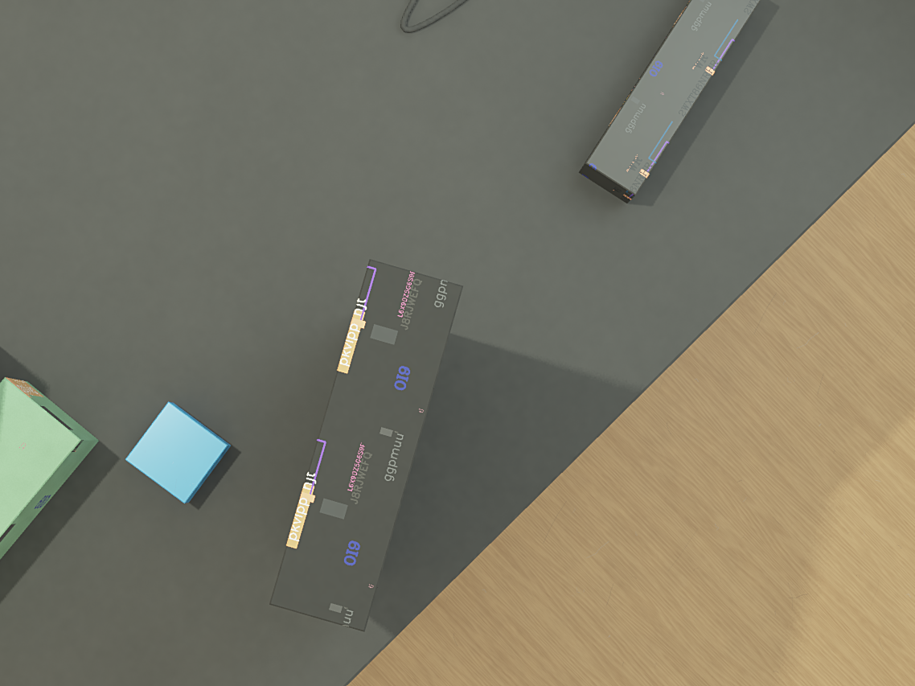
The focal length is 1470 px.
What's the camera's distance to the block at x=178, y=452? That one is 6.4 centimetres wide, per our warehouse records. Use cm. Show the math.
Real size ≈ 6.4 cm (given)
Endpoints: (147, 429), (208, 474)
Size in pixels = sqrt((208 - 147)^2 + (474 - 429)^2) = 76 px
Distance from the camera = focal length * real size / size in pixels = 1470 * 6.4 / 76 = 123.8 cm
